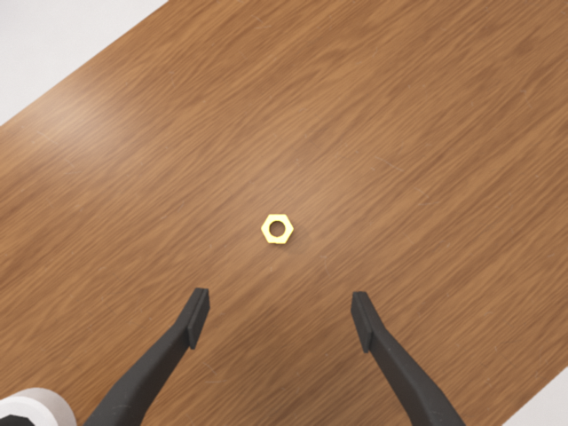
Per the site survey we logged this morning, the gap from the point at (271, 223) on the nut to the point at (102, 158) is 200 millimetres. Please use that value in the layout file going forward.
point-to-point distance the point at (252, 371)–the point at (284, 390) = 33 millimetres
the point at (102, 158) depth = 303 millimetres
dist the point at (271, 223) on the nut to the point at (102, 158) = 200 millimetres
